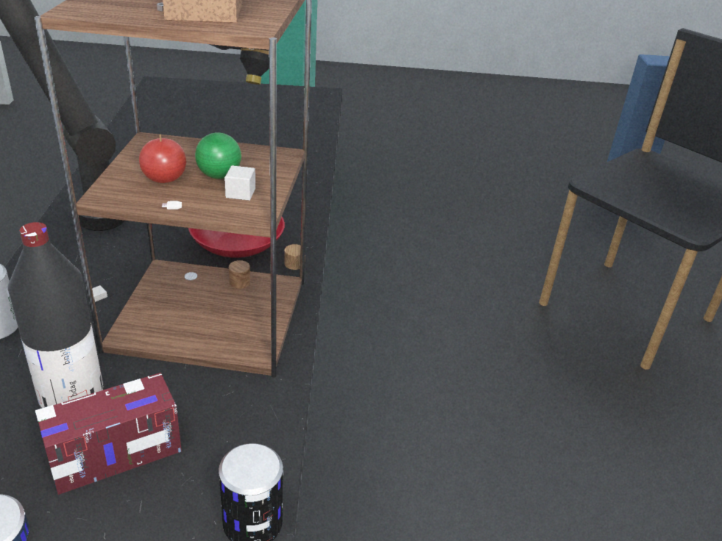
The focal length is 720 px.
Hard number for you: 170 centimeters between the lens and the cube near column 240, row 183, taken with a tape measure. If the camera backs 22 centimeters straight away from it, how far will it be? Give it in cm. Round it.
That comes to 192 centimeters.
